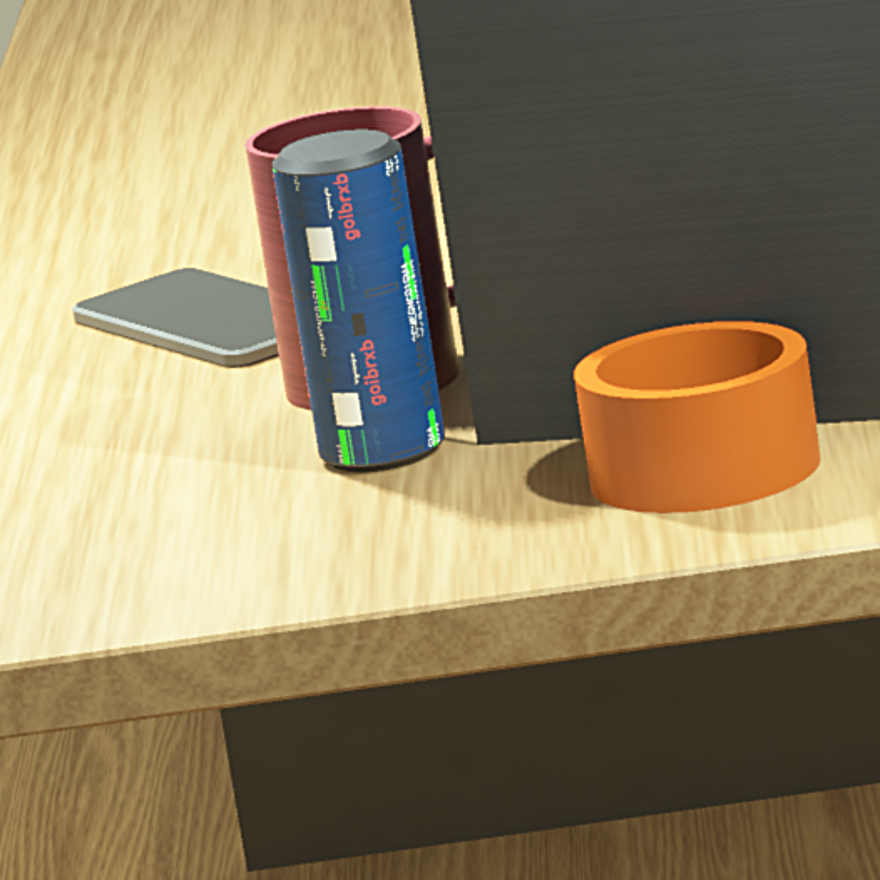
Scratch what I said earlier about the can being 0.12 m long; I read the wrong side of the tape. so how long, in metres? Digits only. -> 0.14
